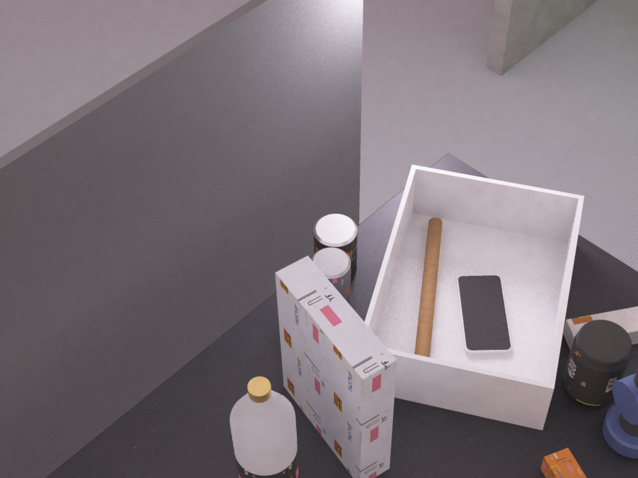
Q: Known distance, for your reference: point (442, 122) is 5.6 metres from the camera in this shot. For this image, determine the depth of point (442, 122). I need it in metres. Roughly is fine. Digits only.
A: 5.6
